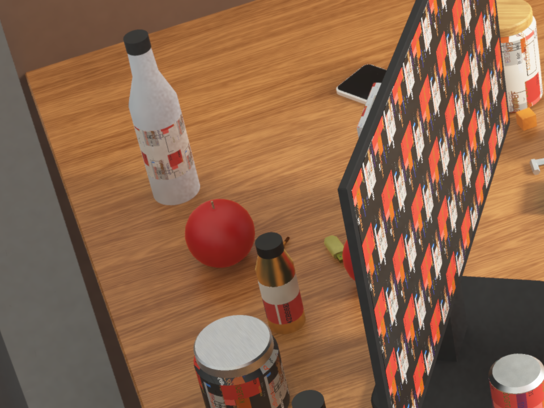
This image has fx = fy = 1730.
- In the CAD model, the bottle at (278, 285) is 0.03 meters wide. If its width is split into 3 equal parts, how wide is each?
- 0.01 meters
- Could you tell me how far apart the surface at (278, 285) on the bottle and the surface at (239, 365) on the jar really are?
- 0.11 meters
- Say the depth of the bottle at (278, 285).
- 1.38 meters
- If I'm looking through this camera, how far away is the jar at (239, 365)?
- 1.29 meters
